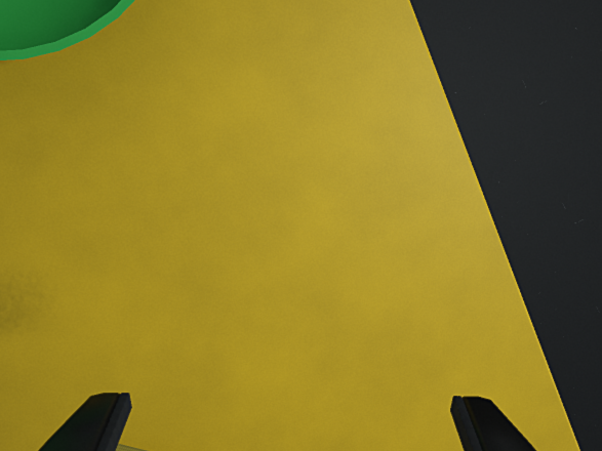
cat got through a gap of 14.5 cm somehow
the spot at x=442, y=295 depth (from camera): 25 cm
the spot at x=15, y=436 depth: 22.1 cm
